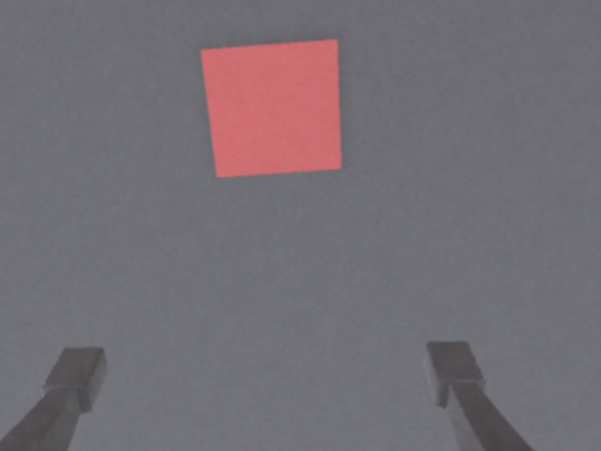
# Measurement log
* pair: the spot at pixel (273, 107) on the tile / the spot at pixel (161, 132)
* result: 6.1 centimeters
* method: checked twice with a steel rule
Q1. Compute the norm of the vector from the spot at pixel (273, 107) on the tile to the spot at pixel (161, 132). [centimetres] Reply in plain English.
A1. It's 6.1 centimeters.

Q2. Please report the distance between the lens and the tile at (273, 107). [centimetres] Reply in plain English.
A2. The depth is 30.3 centimeters.

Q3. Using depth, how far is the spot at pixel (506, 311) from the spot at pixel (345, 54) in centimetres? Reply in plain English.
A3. I get 18.7 centimeters.

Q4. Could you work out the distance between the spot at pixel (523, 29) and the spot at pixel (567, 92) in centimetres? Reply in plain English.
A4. I get 4.2 centimeters.

